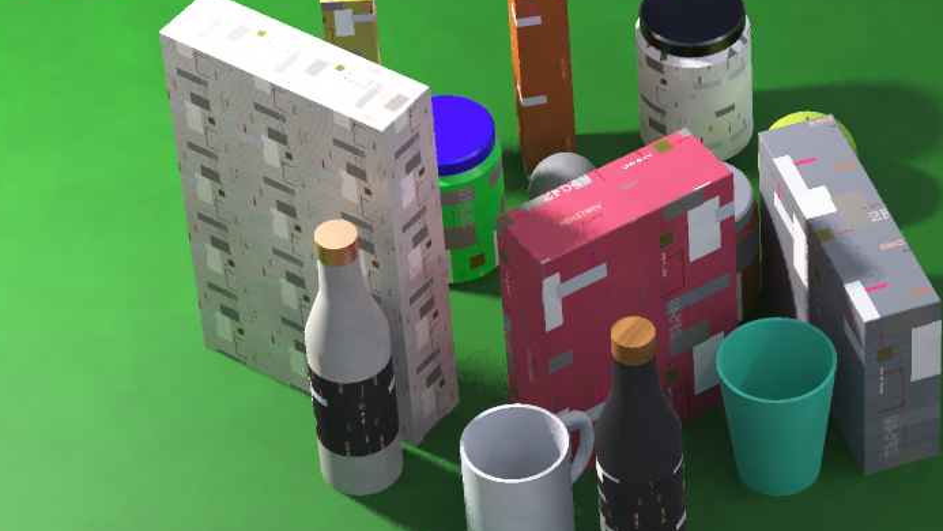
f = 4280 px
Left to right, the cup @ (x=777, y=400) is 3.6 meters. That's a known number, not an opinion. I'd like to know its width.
3.6 meters can't be right. It looks like about 0.07 meters.
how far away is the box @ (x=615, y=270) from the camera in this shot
3 meters
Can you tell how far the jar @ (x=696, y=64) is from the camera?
3.27 meters
